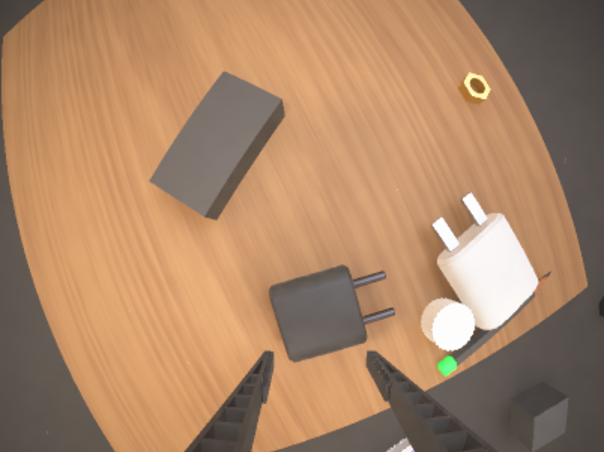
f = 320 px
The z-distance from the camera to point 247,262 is 162 mm.
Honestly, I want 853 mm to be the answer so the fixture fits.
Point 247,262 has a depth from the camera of 162 mm.
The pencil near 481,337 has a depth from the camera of 150 mm.
